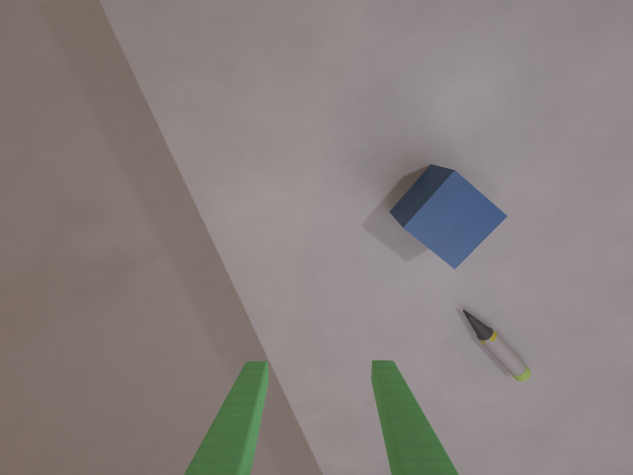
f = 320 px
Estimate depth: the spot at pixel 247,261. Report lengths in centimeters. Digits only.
29.5

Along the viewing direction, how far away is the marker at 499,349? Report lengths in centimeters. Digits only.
29.8

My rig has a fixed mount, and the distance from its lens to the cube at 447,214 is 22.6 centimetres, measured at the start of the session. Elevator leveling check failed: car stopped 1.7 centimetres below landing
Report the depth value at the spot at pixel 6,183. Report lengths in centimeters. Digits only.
101.7

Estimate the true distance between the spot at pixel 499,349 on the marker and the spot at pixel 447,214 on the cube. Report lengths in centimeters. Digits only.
16

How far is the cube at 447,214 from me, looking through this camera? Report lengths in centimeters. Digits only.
22.6

